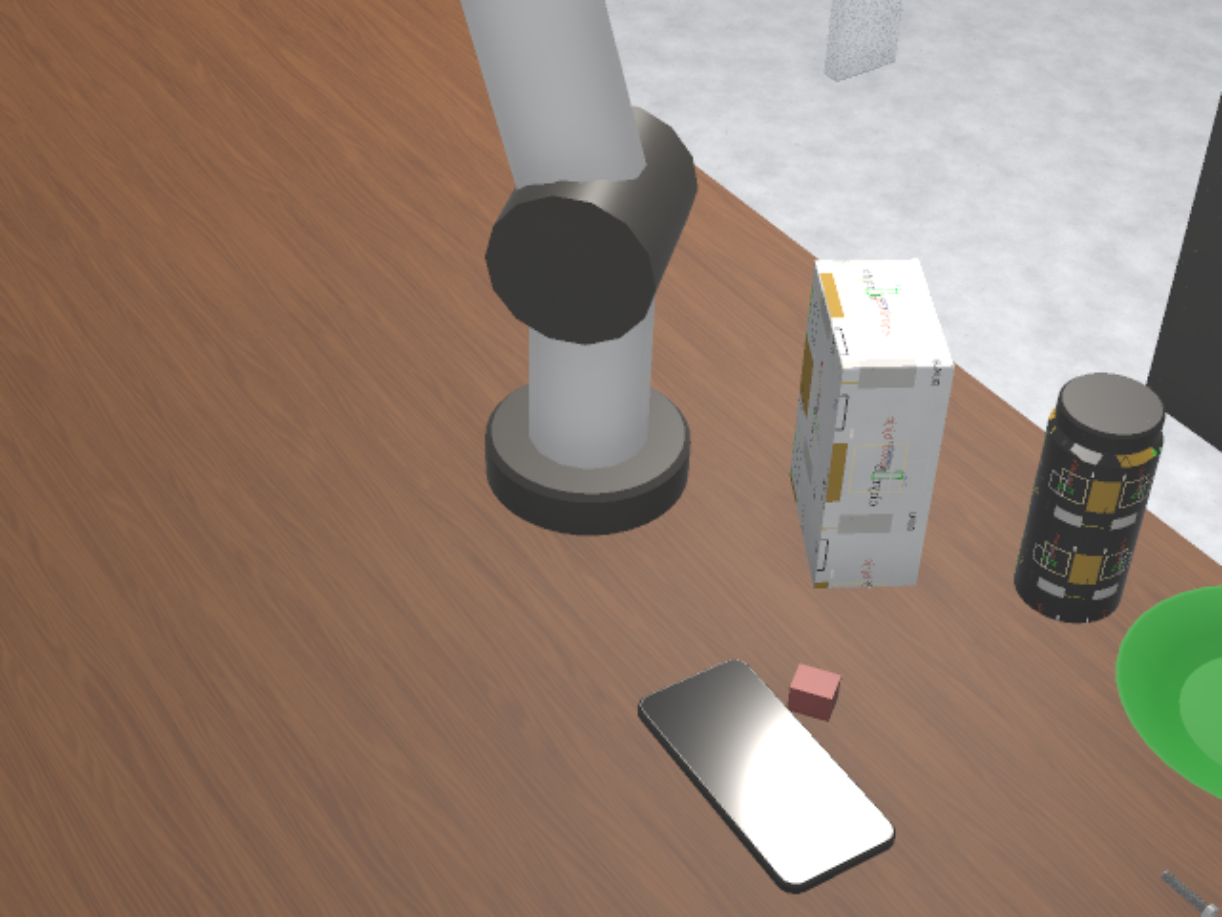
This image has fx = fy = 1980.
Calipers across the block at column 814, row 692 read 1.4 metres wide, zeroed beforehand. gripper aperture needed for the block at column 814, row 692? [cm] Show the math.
1.4 metres can't be right, so I'll go by the picture.
Distance ≈ 111.4 cm
Edges: (790, 686), (836, 699)
Size in the image = √((836 - 790)² + (699 - 686)²) = 48 px
Actual size = distance × size in the image / focal length = 111.4 × 48 / 1980 = 2.7 cm
